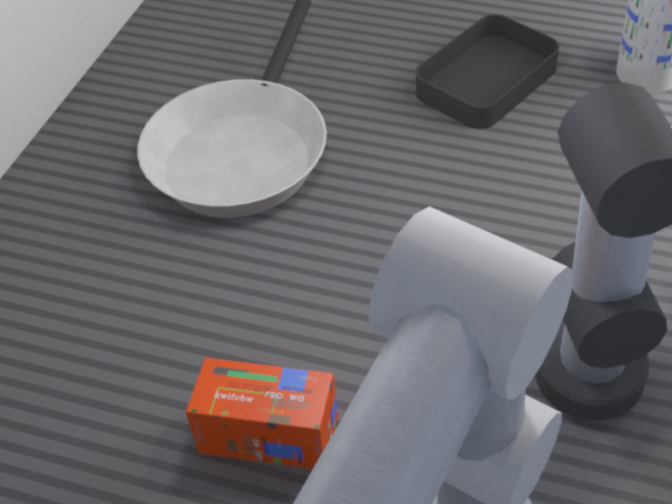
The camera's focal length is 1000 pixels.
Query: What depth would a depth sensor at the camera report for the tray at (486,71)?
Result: about 140.2 cm
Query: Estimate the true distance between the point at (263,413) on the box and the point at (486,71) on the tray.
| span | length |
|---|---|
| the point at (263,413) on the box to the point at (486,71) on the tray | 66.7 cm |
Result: 66.7 cm
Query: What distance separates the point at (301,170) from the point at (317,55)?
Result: about 24.6 cm
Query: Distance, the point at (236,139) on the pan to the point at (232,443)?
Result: about 48.1 cm
